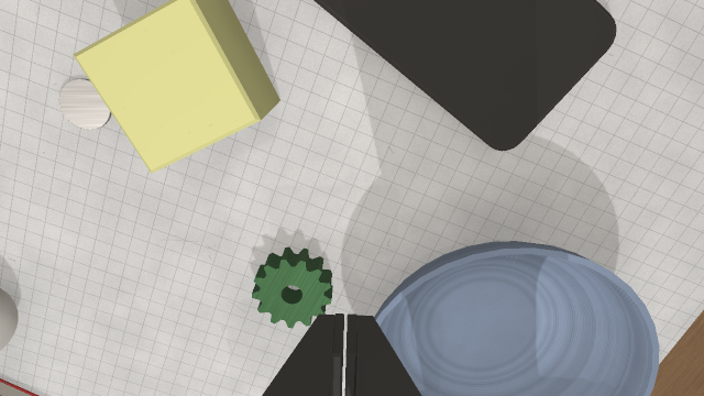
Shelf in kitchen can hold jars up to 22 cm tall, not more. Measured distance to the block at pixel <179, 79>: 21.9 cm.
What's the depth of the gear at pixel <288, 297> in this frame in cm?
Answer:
32.6 cm
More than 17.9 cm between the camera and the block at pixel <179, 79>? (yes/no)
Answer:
yes
